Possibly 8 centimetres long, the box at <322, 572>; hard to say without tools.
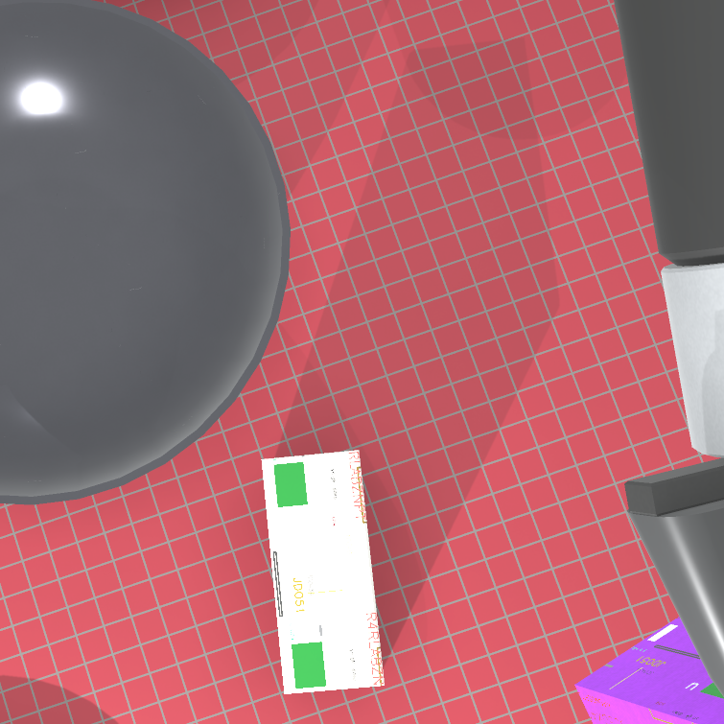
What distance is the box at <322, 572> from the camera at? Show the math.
True size ≈ 8.0 cm
Opposite edges: (311, 455), (334, 689)
Size in pixels = √((334 - 311)² + (689 - 455)²) = 235 px
Focal length ≈ 1710 px
Distance from the camera = focal length × true size / size in pixels = 1710 × 8.0 / 235 = 58.2 cm
